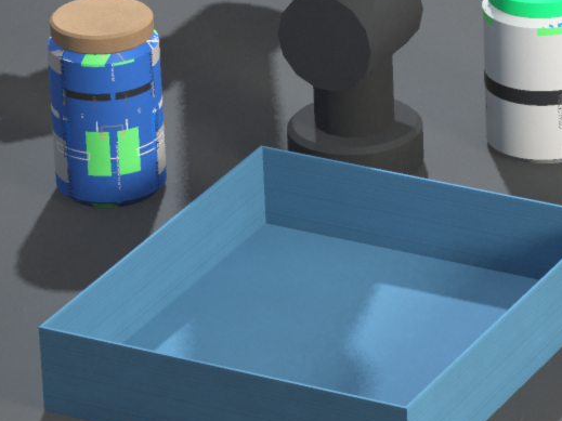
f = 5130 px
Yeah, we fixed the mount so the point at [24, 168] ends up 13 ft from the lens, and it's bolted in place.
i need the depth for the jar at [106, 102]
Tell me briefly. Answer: Measured from the camera, the jar at [106, 102] is 12.6 ft away.
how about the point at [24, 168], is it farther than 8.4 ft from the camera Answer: Yes
